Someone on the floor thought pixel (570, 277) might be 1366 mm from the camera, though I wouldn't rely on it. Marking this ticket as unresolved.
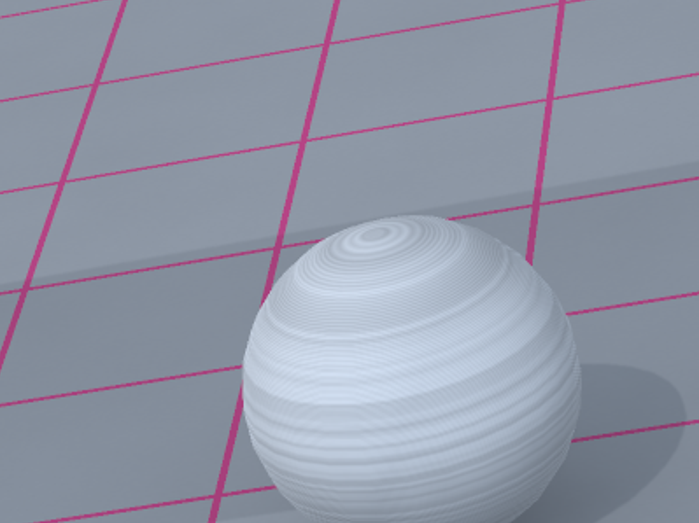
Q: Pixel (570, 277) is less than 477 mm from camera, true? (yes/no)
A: no
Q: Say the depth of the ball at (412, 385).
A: ~535 mm
